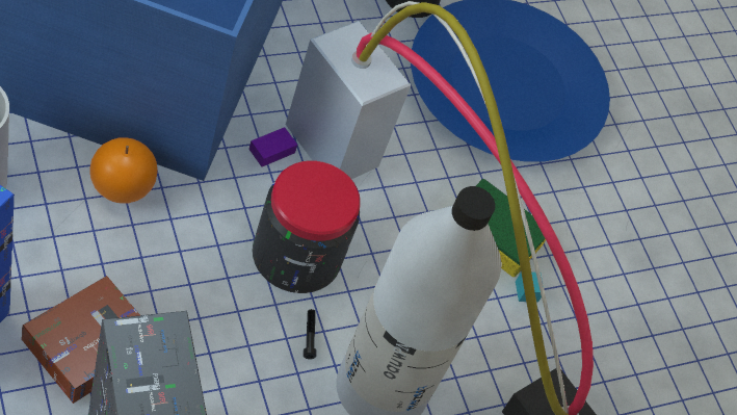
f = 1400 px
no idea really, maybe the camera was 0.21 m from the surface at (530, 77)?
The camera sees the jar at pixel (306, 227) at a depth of 1.25 m.
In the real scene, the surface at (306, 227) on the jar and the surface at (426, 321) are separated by 0.19 m, point to point.
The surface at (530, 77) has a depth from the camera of 1.55 m.
